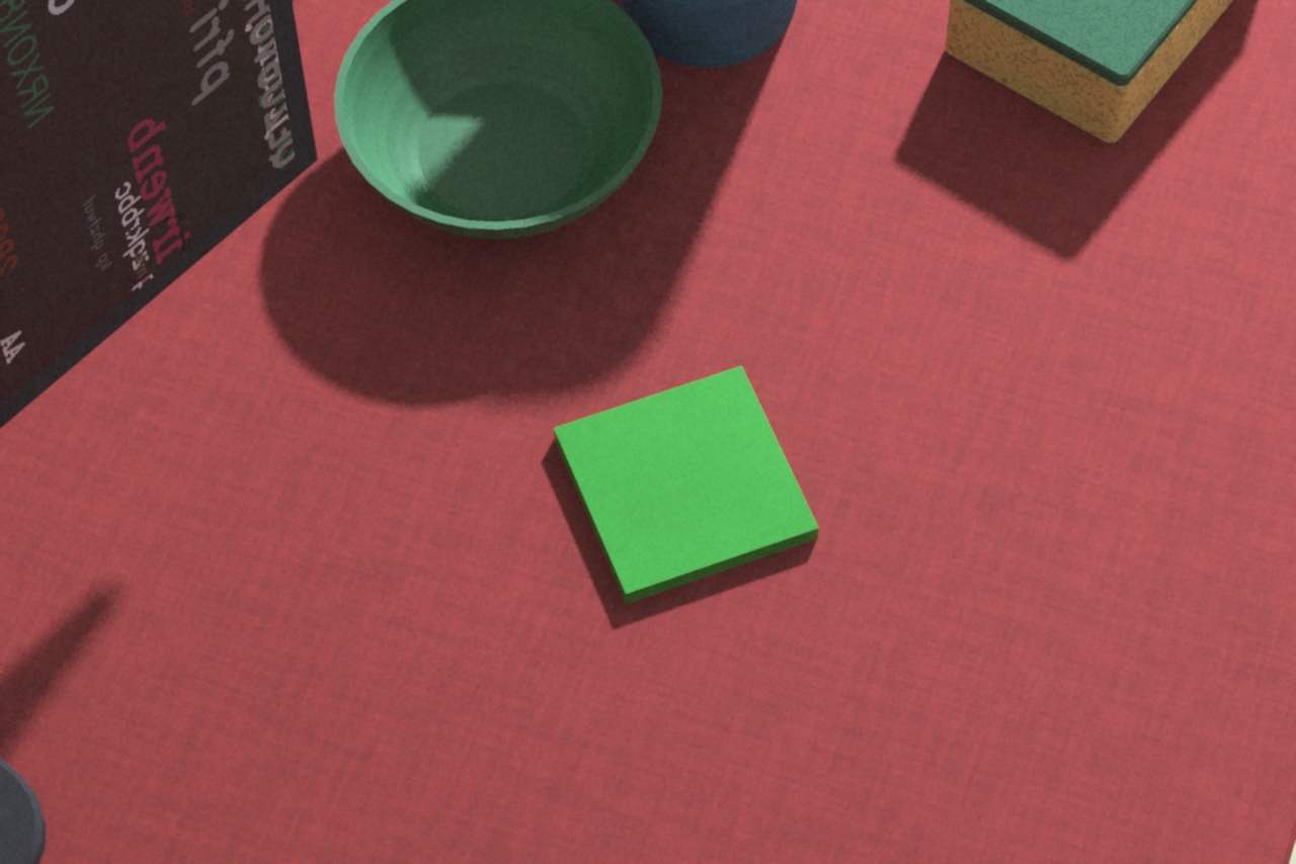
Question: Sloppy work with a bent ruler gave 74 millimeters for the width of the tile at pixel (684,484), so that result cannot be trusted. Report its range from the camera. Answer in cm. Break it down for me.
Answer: True size ≈ 6.6 cm
Endpoints: (589, 516), (780, 450)
Size in the image = √((780 − 589)² + (516 − 450)²) = 202 px
Focal length ≈ 3240 px
Depth = focal length × true size / size in the image = 3240 × 6.6 / 202 = 105.9 cm
